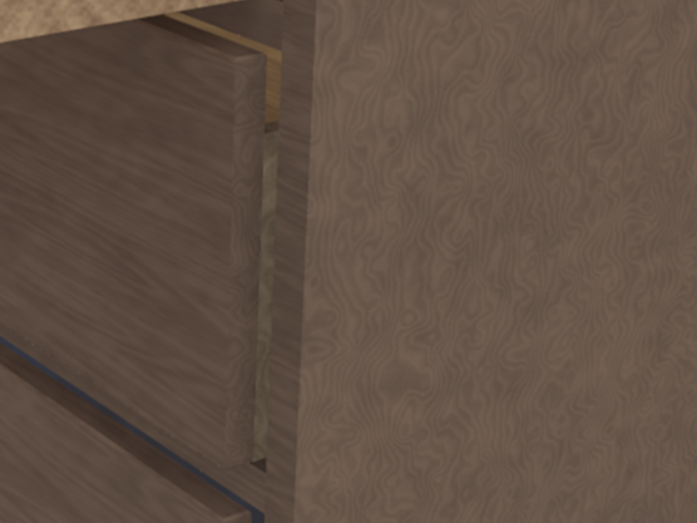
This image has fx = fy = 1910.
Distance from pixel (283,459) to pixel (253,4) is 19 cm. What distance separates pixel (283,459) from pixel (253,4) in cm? Straight line: 19 cm.
